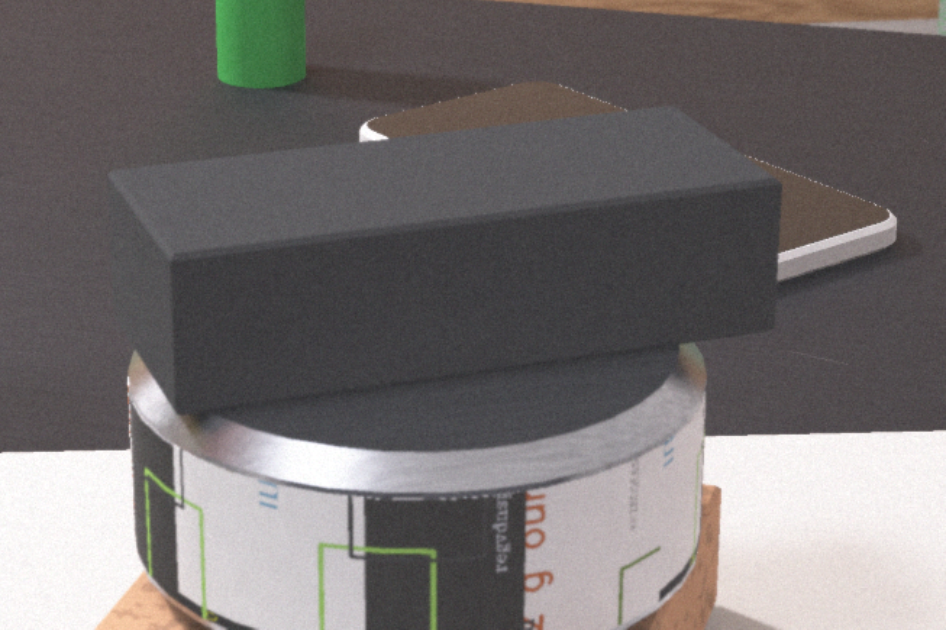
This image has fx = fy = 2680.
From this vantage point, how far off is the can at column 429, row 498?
Around 14 inches.
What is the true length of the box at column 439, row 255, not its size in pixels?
3.9 inches or so.
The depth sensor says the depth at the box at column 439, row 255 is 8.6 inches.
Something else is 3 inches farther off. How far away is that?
It works out to 11.6 inches.
